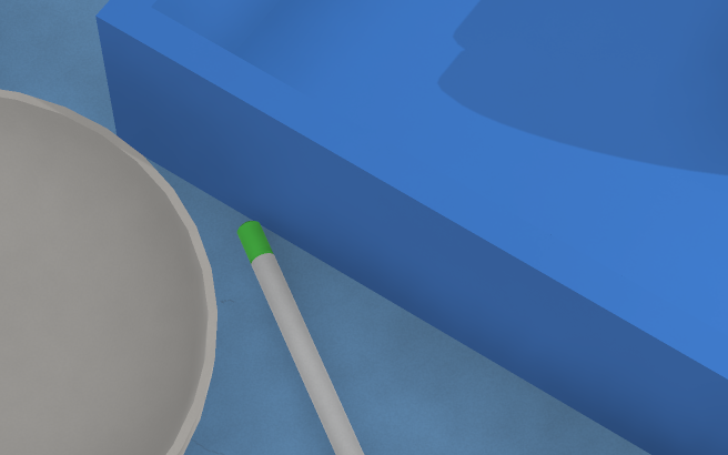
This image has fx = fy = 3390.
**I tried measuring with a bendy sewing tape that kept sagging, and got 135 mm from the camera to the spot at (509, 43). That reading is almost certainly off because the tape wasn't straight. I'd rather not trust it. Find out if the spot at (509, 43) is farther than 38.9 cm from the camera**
yes

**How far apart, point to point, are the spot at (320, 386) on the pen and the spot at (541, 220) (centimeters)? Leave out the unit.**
9.9

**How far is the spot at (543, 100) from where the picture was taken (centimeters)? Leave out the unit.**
117.1

